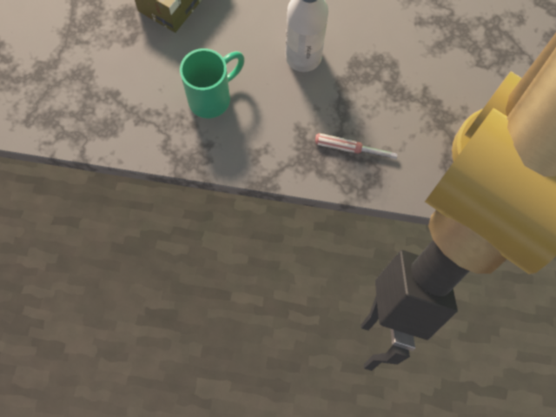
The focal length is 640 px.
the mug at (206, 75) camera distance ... 0.971 m.
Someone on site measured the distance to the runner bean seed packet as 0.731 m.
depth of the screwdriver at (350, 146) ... 0.943 m.
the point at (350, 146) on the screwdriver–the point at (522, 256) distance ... 0.432 m.
